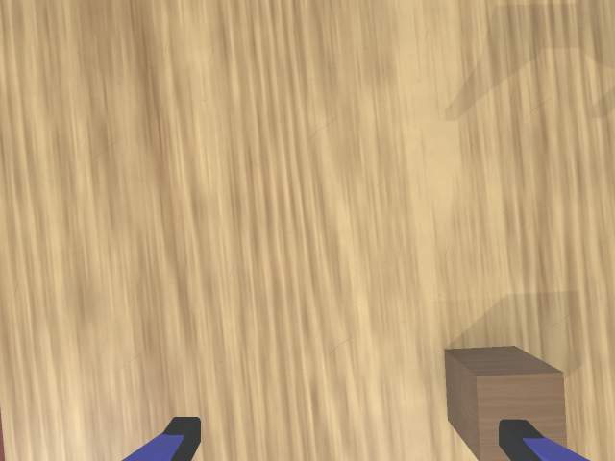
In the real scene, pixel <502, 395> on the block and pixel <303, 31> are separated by 29.2 centimetres, point to point.
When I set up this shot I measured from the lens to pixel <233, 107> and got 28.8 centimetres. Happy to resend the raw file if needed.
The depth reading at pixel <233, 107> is 28.8 centimetres.
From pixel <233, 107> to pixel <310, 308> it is 16.7 centimetres.
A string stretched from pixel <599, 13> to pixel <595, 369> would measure 27.5 centimetres.
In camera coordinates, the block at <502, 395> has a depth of 23.2 centimetres.
